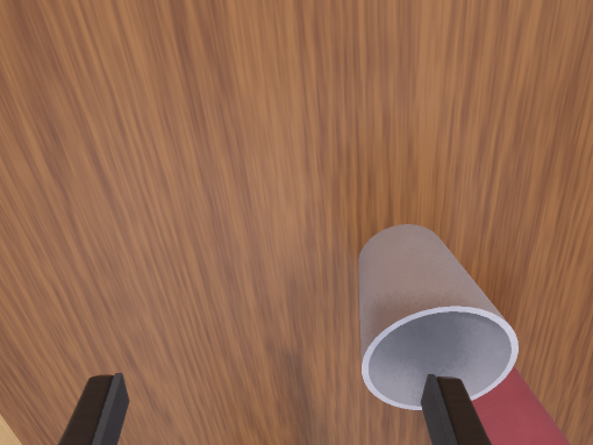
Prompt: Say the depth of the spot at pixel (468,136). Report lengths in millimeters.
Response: 254 millimetres.

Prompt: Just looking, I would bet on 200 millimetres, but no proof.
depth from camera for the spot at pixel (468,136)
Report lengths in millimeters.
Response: 254 millimetres.

